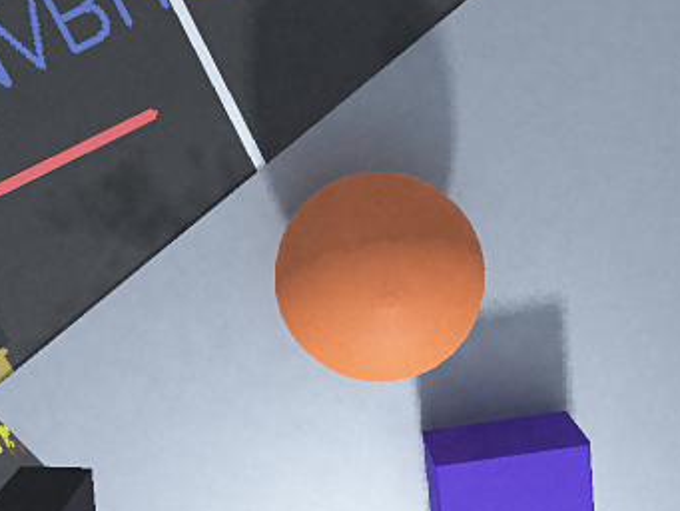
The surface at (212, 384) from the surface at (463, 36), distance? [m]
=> 0.127
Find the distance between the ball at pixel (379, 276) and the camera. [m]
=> 0.225
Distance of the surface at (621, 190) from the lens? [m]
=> 0.281
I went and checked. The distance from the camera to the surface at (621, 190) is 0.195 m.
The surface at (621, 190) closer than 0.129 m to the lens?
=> No.
